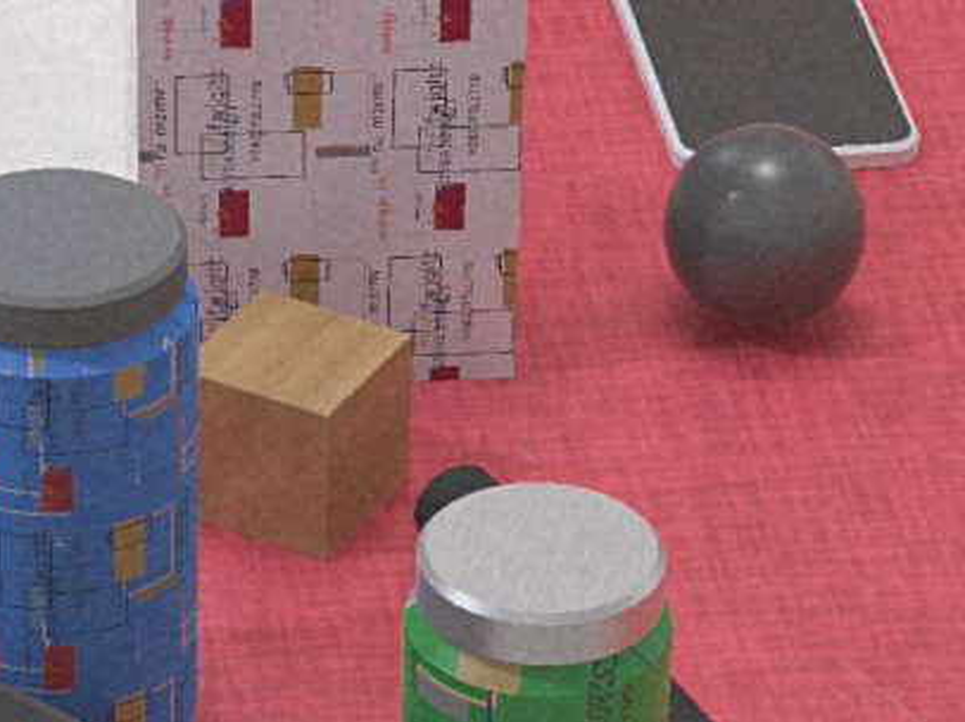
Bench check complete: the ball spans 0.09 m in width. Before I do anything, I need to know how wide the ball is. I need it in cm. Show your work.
True span: about 9.0 cm (your figure)
There's nothing to calculate: the width is 9.0 cm.
